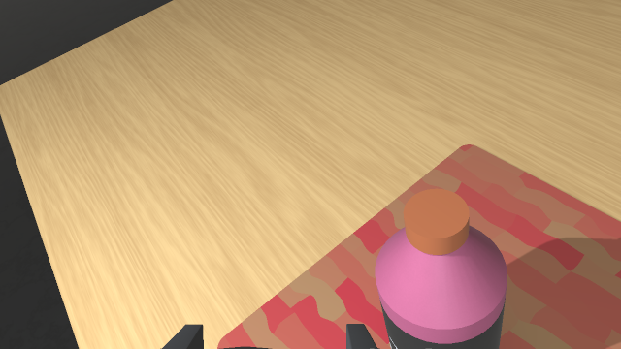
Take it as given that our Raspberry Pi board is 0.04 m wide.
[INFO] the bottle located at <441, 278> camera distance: 0.23 m
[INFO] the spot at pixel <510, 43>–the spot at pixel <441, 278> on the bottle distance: 0.44 m
